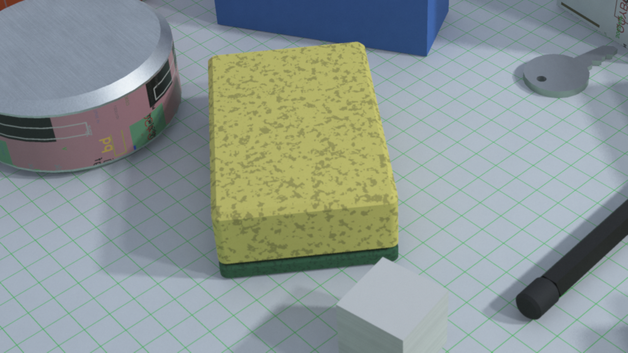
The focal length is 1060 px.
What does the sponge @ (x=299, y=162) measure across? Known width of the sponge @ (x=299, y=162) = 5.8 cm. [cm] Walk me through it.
True span ≈ 5.8 cm, as given
There's nothing to calculate: the width is 5.8 cm.
